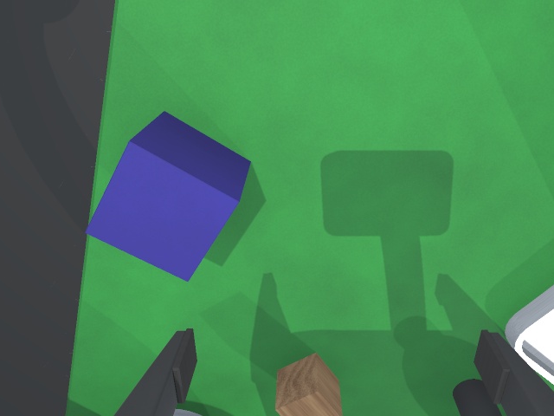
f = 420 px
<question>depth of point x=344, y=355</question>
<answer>0.245 m</answer>
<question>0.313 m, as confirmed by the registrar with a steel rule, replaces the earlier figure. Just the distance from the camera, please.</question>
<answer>0.313 m</answer>
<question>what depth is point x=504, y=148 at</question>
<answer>0.235 m</answer>
